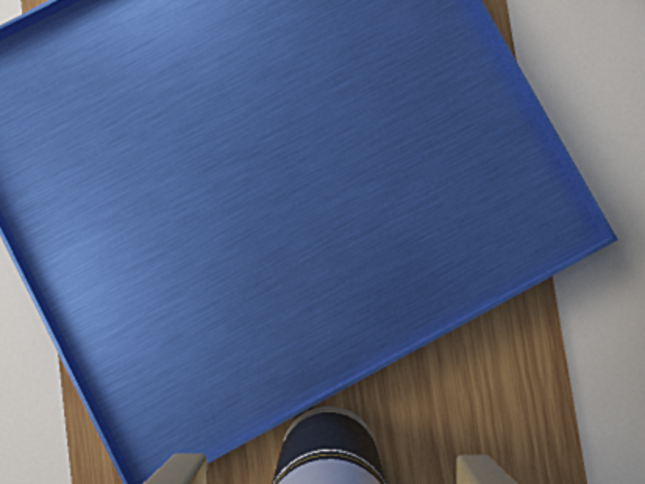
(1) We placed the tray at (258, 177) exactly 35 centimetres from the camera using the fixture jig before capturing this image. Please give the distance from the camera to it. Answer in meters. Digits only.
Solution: 0.35
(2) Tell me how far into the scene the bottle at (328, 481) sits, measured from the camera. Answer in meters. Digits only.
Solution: 0.223
